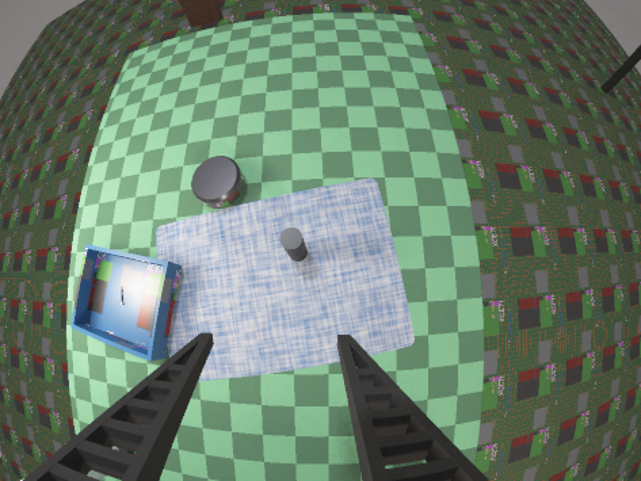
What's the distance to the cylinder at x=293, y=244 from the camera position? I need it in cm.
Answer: 36 centimetres
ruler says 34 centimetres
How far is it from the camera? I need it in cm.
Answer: 34 centimetres
